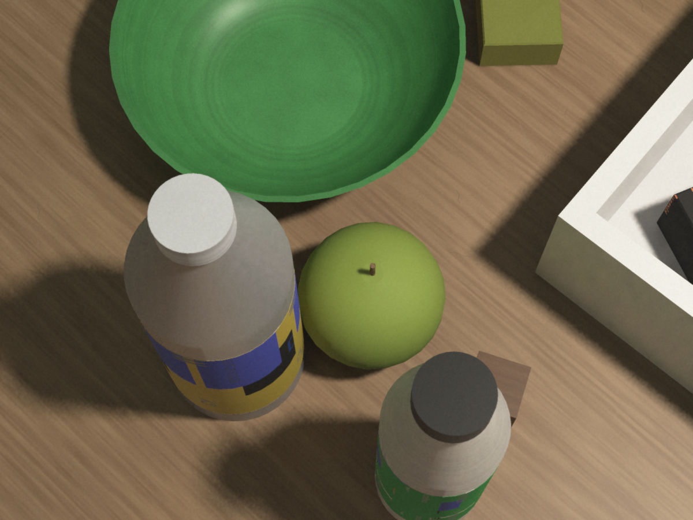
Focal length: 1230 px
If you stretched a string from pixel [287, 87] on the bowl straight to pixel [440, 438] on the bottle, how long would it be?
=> 27.1 cm
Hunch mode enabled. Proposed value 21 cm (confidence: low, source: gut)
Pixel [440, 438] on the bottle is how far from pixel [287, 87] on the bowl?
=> 27.1 cm
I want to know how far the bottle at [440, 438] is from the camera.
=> 43.2 cm
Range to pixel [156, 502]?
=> 57.7 cm
